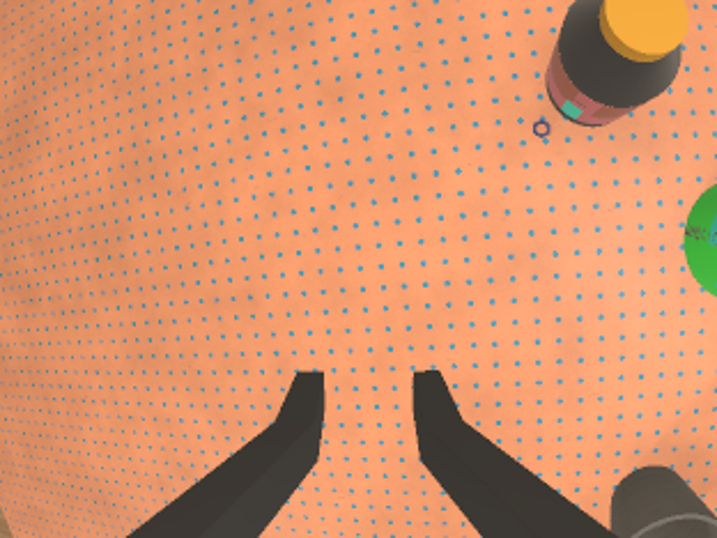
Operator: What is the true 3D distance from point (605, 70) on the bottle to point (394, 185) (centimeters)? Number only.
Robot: 16.3
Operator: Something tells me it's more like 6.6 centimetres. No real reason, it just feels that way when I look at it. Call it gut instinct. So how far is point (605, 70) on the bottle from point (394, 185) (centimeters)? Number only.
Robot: 16.3
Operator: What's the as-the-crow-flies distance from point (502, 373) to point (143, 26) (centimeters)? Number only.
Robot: 35
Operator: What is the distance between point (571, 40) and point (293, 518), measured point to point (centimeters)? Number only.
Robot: 36.9
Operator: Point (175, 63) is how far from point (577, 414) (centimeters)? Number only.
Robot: 36
